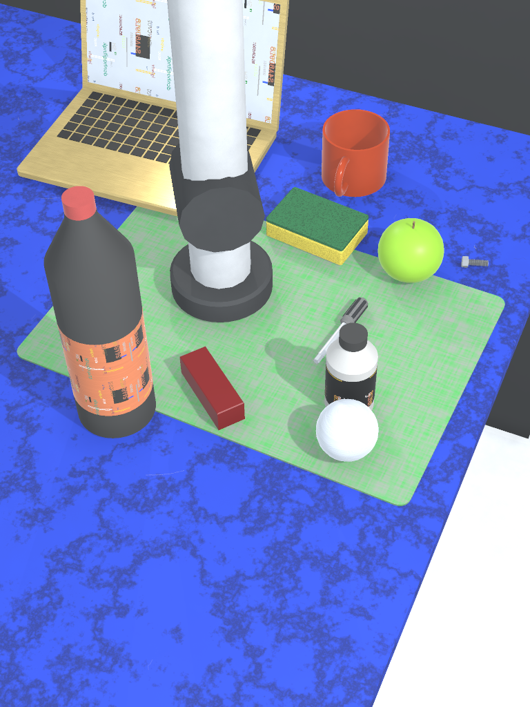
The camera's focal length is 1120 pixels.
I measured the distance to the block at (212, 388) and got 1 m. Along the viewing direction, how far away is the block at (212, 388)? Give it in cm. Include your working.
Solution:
Distance from the camera = 100.0 cm (as stated)
There's nothing to calculate: the depth is 100.0 cm.
